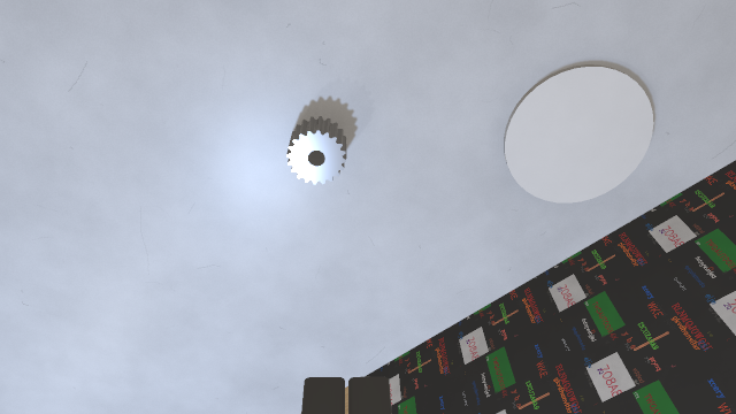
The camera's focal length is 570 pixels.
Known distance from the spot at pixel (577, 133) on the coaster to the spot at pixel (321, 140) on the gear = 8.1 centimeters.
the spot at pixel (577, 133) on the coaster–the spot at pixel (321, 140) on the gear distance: 8.1 centimeters
